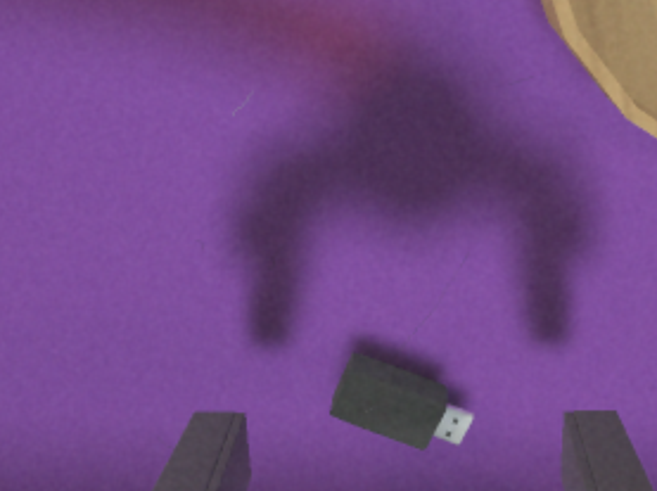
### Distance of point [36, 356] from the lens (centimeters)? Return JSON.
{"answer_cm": 18.6}

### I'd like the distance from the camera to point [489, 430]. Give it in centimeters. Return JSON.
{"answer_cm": 18.2}

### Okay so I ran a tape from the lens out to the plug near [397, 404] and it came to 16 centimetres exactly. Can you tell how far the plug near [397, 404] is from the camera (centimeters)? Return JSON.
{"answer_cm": 16}

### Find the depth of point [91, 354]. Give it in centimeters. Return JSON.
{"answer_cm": 17.2}

